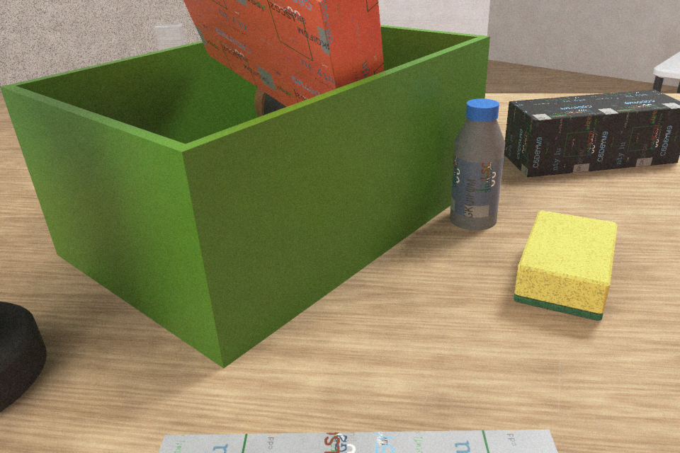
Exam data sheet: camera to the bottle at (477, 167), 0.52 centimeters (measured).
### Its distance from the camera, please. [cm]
That 0.52 centimeters doesn't fit this picture. I'd estimate 53.7 centimeters.

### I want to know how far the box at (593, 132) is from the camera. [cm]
~65.7 centimeters

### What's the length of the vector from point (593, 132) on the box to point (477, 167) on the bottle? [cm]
~21 centimeters

